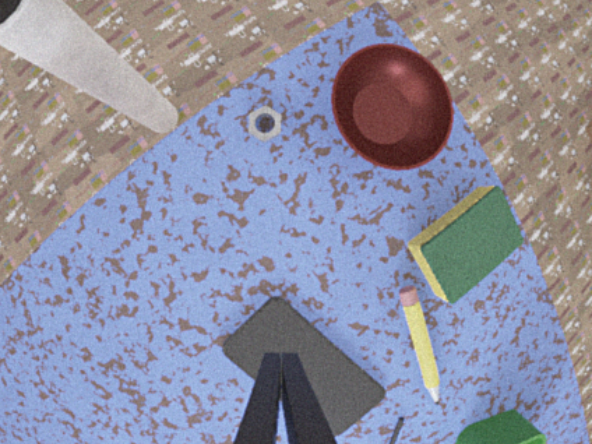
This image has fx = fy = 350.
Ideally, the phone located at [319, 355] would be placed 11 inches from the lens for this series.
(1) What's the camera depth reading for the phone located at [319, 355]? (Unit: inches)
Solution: 11.8
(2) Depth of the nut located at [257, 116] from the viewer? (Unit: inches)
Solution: 10.8
